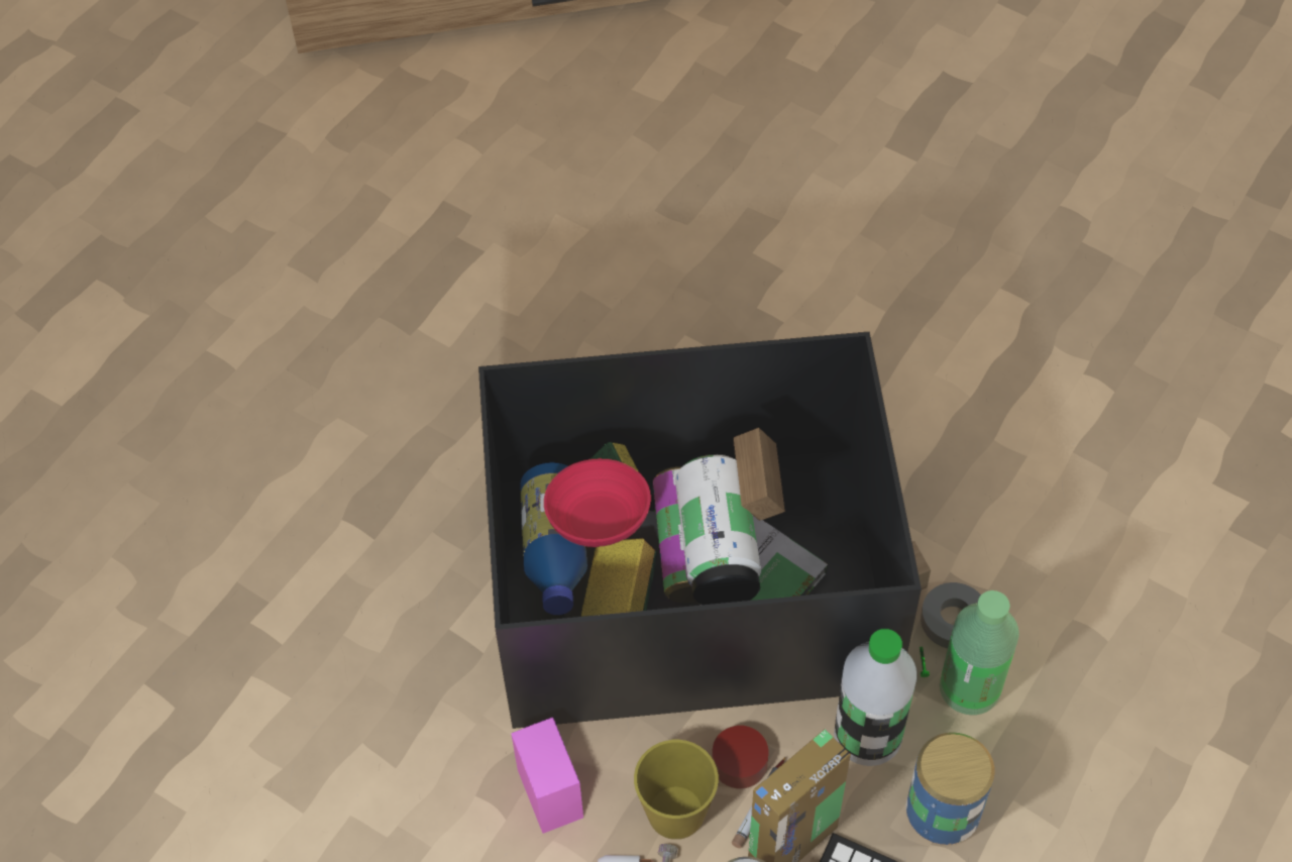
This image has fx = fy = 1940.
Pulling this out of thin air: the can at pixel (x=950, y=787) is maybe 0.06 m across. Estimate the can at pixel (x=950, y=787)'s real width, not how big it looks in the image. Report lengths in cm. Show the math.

Depth ≈ 182.4 cm
Edge pixels: (912, 776), (986, 800)
Span in the image = √((986 - 912)² + (800 - 776)²) = 78 px
True span = depth · span in the image / focal length = 182.4 · 78 / 1940 = 7.3 cm
